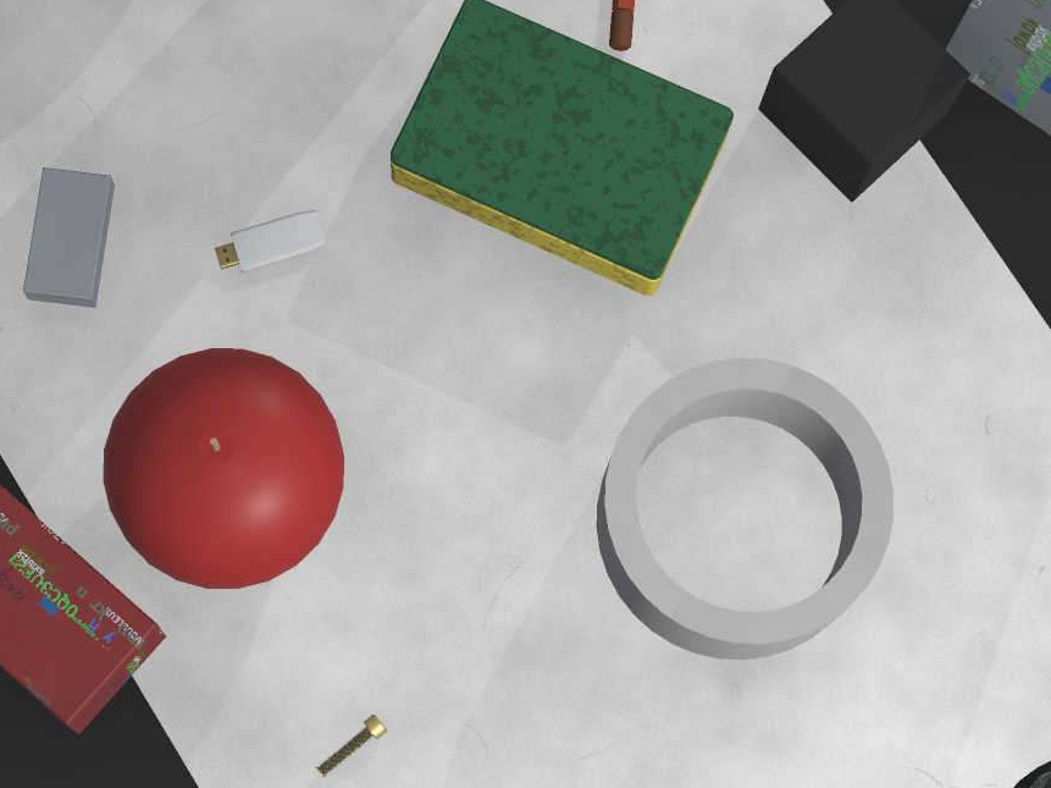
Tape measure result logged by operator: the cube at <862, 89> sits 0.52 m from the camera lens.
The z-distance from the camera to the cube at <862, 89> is 0.52 m.
